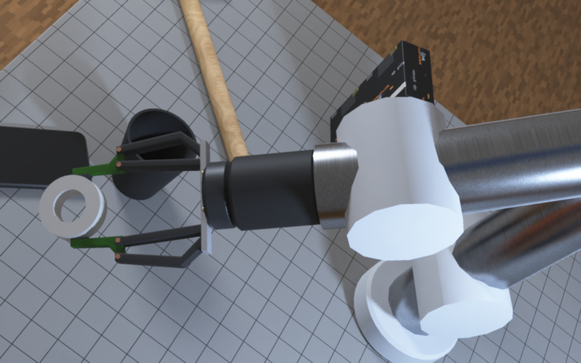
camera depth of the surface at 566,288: 1328mm.
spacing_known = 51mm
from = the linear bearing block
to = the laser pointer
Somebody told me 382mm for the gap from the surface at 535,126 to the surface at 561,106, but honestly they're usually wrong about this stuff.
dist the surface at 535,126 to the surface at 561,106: 2114mm.
